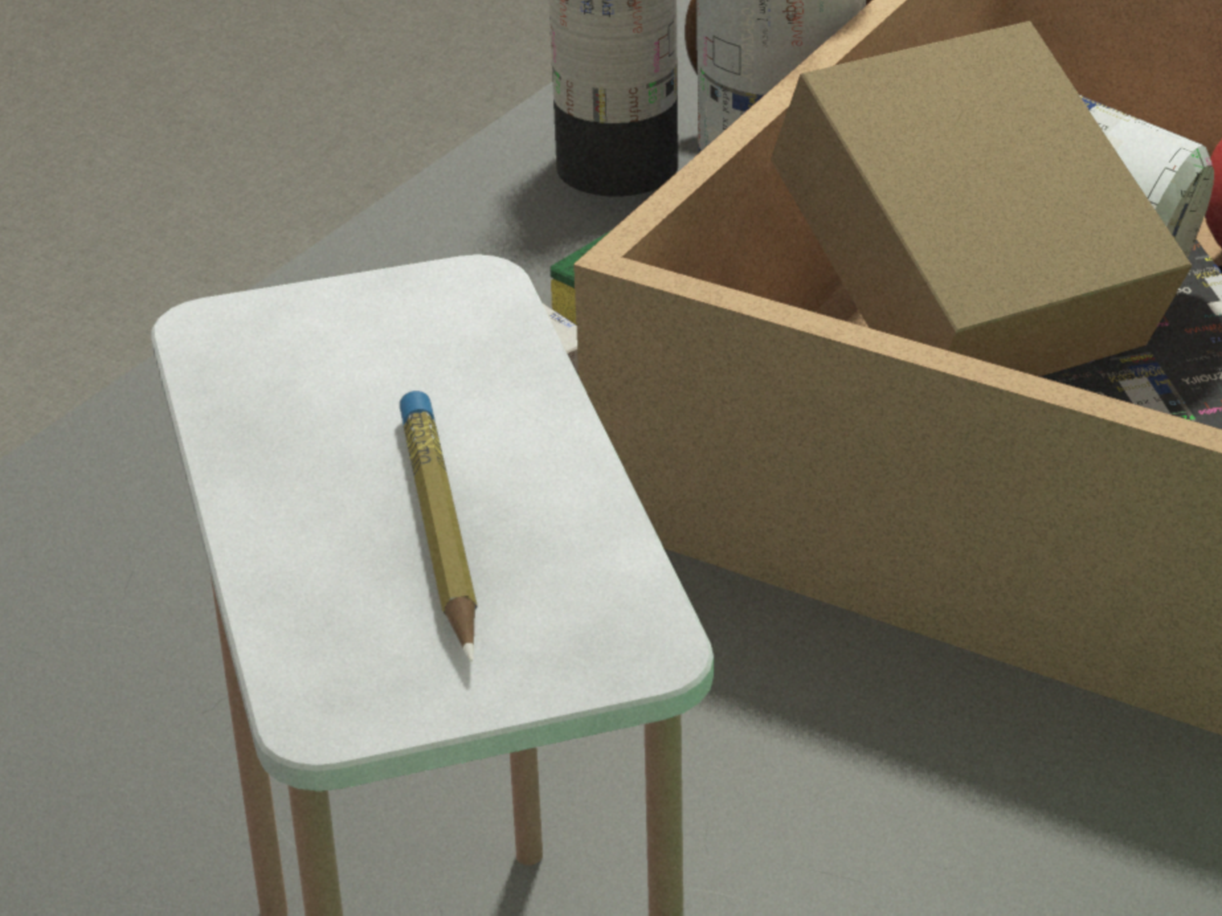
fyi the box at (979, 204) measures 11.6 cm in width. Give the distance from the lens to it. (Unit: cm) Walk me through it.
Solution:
Actual span = 11.6 cm (your figure)
Endpoints: (848, 291), (1099, 126)
Span in pixels = sqrt((1099 - 848)^2 + (291 - 126)^2) = 300 px
Focal length ≈ 2570 px
Distance from the camera = focal length * actual span / span in pixels = 2570 * 11.6 / 300 = 99.4 cm
